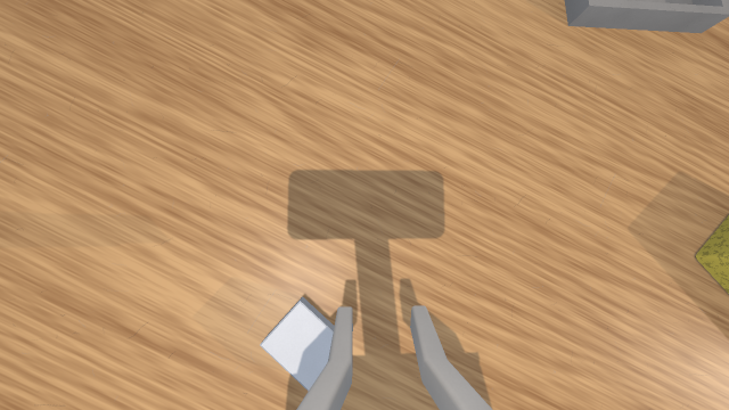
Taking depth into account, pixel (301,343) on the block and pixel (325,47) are 7.7 inches apart.
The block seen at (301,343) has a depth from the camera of 7.1 inches.
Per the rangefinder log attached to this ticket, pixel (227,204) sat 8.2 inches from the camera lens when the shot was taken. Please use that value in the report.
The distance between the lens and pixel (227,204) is 8.2 inches.
